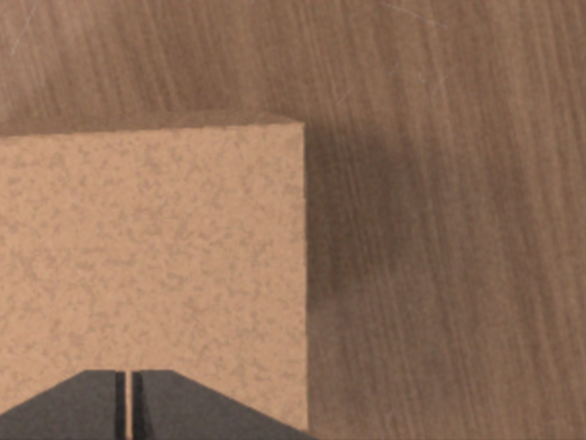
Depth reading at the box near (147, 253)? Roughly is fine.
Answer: About 24 centimeters.
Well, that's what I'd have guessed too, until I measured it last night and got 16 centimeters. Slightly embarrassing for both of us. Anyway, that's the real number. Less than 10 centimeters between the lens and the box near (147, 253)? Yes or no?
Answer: No.
